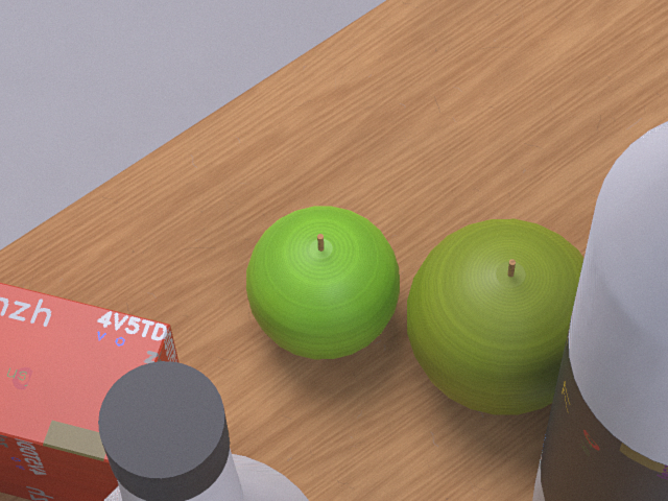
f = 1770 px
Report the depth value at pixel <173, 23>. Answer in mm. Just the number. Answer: 1608
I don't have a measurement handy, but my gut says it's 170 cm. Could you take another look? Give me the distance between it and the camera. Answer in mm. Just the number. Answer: 1608
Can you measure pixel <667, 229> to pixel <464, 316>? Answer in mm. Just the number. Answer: 207
